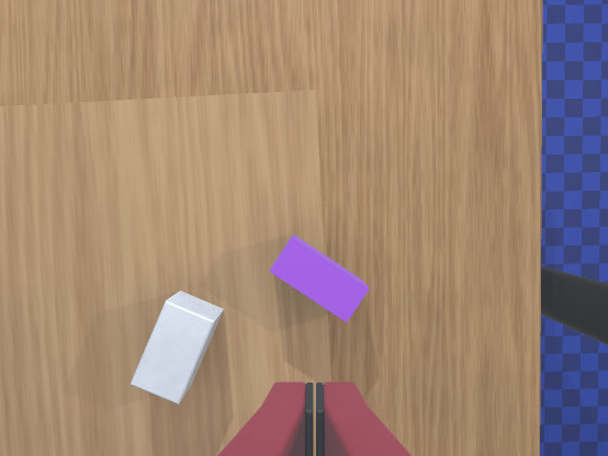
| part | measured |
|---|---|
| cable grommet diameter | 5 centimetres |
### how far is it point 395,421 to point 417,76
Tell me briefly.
Roughly 25.1 centimetres.

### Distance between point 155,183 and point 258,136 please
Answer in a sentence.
My estimate is 8.1 centimetres.

